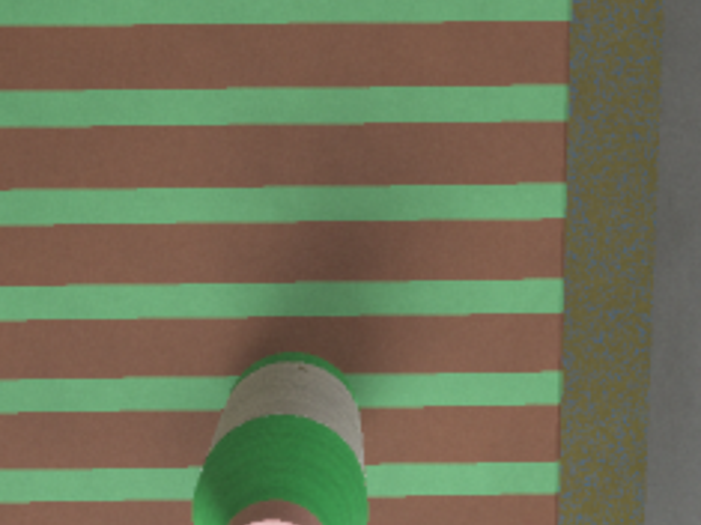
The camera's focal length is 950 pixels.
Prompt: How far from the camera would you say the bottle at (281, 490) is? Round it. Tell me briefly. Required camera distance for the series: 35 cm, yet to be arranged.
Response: About 26 cm.

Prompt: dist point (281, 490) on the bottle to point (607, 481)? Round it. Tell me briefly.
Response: ~102 cm

